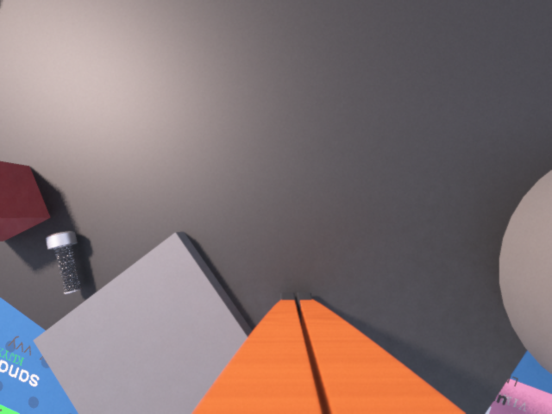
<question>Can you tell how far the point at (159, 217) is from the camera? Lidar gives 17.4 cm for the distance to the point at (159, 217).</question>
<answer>17.4 cm</answer>
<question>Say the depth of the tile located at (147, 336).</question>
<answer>16.4 cm</answer>
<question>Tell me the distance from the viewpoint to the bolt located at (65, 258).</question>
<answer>17.2 cm</answer>
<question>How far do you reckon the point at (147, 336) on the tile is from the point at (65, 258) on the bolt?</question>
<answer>5.5 cm</answer>
